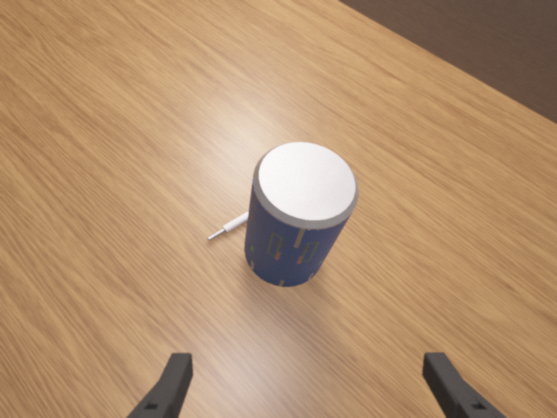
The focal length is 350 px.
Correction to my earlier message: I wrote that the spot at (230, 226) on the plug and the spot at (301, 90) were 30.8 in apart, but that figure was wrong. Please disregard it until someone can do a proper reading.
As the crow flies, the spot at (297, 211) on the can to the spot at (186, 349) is 5.7 in.
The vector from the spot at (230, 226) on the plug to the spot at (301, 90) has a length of 9.2 in.
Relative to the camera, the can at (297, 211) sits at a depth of 8.7 in.
